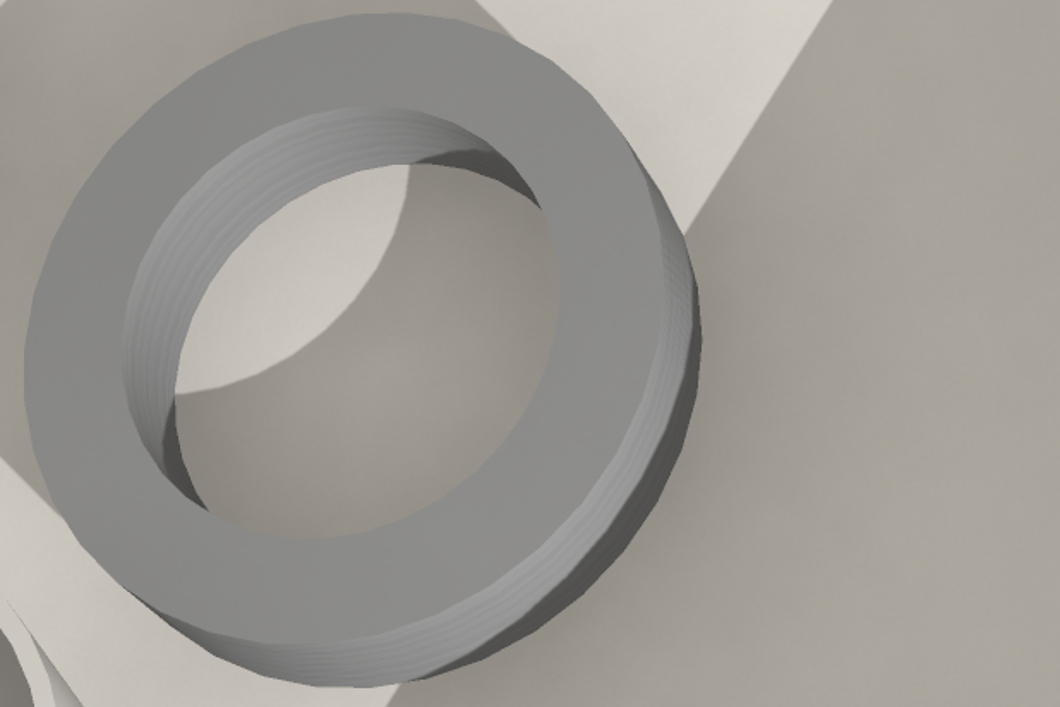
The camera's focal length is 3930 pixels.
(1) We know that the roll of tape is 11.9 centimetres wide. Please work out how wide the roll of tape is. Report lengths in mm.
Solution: 119 mm
